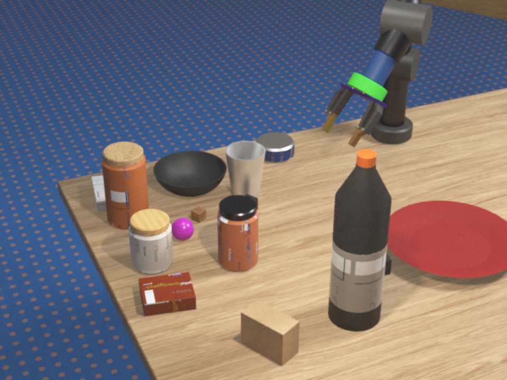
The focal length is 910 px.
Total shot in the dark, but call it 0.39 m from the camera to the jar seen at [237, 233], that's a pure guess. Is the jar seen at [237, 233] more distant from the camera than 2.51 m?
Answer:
no
